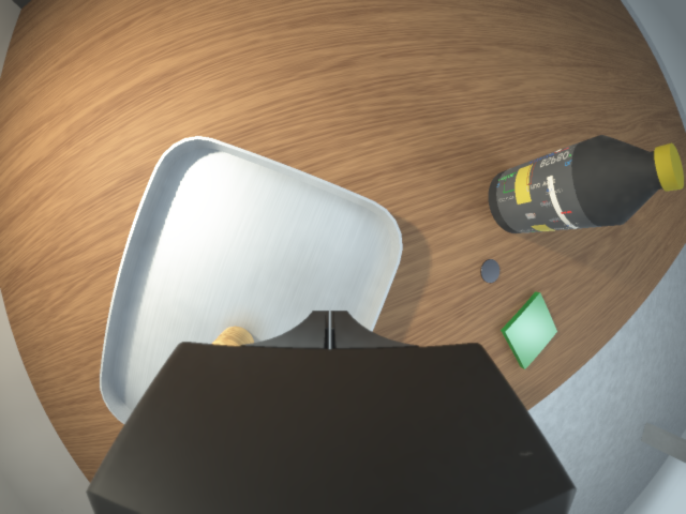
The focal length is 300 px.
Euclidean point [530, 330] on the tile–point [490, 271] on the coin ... 9cm
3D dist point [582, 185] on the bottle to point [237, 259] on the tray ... 27.8cm
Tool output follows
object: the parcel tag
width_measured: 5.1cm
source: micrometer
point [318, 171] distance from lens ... 25.3cm
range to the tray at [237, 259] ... 24.1cm
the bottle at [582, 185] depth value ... 15.6cm
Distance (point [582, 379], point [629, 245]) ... 127.6cm
